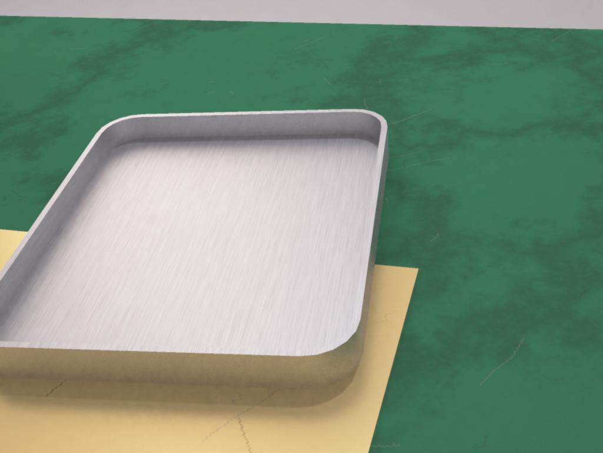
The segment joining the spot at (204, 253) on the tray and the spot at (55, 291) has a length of 5 centimeters.
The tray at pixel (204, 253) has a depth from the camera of 30 centimeters.
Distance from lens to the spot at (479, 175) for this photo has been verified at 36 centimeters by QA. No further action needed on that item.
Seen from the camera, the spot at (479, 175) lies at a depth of 36 centimeters.
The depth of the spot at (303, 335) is 28 centimeters.
